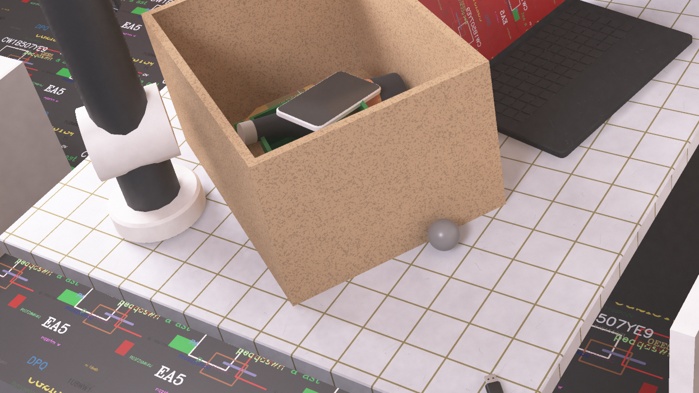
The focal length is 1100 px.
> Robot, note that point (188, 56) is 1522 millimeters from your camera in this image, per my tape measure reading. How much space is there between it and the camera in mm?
The depth is 1522 millimeters.
